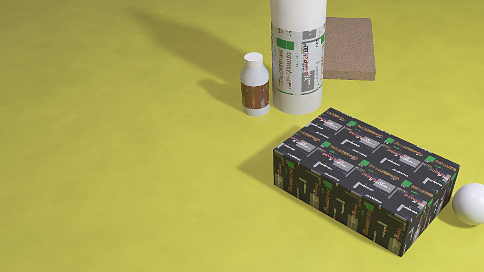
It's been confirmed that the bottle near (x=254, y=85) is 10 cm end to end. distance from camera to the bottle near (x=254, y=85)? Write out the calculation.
Actual span: about 10.0 cm (your figure)
Edge pixels: (253, 52), (255, 115)
Apparent span = sqrt((255 - 253)^2 + (115 - 52)^2) = 63 px
Focal length: about 510 px
Distance = focal length * actual span / apparent span = 510 * 10.0 / 63 = 81.0 cm
